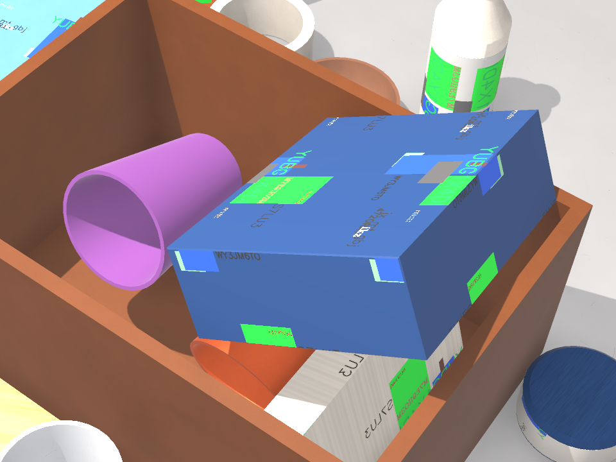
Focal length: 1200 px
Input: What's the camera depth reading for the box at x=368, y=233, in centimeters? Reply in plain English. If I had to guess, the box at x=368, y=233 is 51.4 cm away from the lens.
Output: 65.2 cm, roughly.
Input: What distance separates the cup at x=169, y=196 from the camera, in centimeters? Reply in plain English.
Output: Roughly 79.4 cm from the viewpoint.
